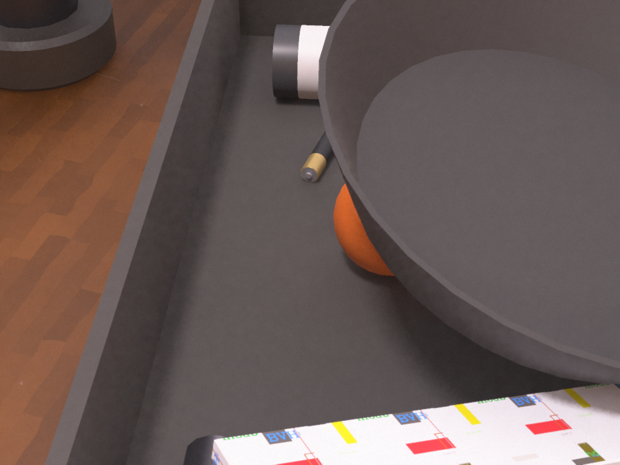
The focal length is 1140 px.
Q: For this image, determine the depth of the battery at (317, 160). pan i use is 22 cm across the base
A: 62.9 cm
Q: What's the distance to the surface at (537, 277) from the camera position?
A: 47.2 cm
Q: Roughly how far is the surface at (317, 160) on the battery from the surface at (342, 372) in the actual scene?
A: 15.4 cm
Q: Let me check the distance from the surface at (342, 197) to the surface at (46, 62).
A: 24.7 cm
